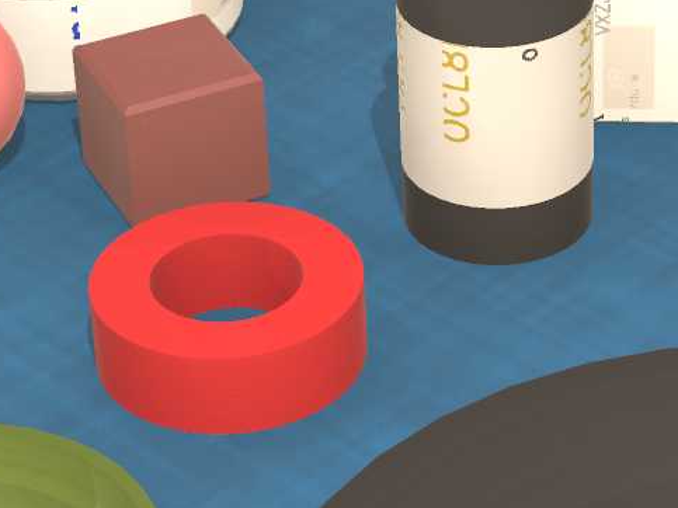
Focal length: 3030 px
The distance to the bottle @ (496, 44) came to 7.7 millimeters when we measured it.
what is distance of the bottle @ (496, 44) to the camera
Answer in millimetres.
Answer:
I think there's been a mix-up: it looks like 631 millimeters, not 7.7 millimeters.
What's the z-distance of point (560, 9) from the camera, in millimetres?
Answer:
632 millimeters
